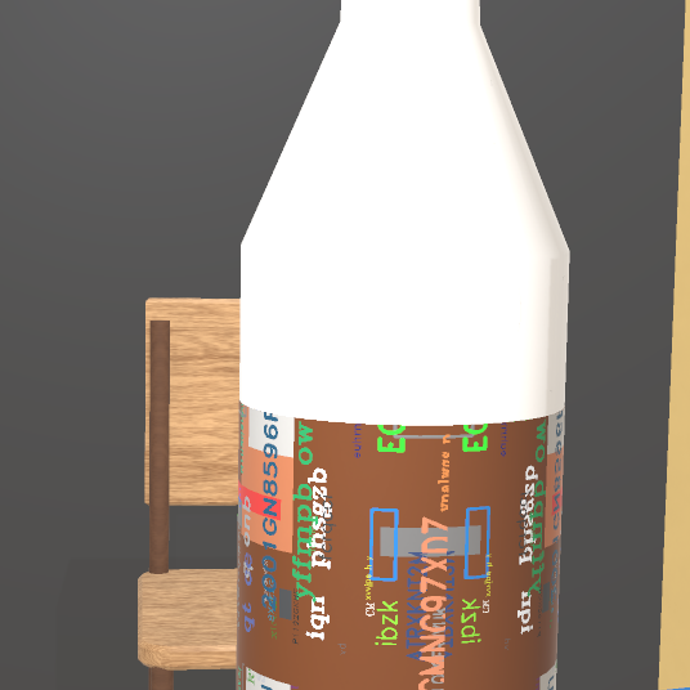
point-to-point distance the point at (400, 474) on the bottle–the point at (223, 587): 86 inches.
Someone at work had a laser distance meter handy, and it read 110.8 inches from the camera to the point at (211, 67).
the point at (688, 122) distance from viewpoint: 106.4 inches.
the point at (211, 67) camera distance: 110.8 inches.
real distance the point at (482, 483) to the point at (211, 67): 96.6 inches.
